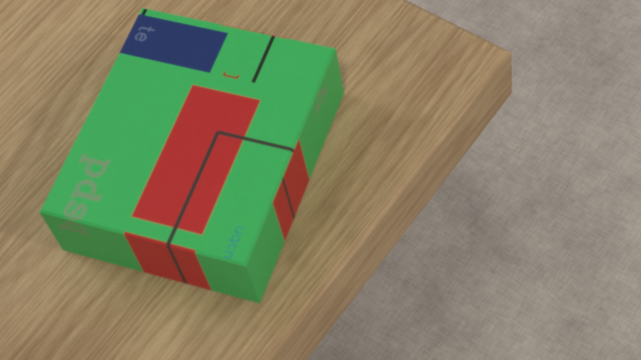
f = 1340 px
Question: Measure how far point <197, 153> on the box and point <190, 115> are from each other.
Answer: 0.015 metres.

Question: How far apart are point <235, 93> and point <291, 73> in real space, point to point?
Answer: 0.02 metres.

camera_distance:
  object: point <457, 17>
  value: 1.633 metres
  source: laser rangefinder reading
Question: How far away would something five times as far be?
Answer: 8.165 metres.

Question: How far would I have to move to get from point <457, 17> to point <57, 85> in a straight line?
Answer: 1.182 metres.

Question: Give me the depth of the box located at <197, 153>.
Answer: 0.436 metres.

